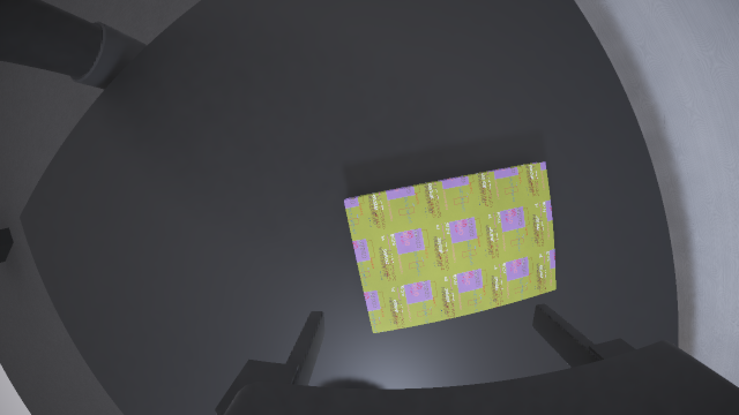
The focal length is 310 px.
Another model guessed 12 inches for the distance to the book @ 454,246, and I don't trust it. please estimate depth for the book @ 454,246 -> Close to 10.8 inches.
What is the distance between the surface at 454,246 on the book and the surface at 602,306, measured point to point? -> About 9 inches, straight-line.
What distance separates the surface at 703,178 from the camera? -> Its depth is about 13.4 inches.
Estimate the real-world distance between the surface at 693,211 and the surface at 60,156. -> They're about 44.7 inches apart.
